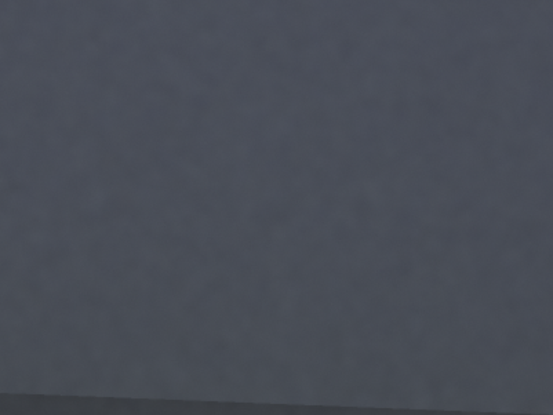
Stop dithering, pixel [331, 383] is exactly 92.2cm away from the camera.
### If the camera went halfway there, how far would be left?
46.1cm

